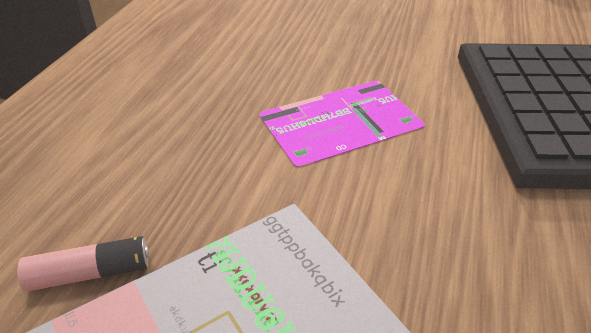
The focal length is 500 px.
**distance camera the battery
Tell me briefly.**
20.7 cm or so.

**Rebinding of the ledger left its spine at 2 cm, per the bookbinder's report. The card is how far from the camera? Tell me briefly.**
29.8 cm, roughly.

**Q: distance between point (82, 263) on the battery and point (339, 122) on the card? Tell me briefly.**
Around 16 cm, point to point.

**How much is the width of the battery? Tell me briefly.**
About 1.4 cm across.

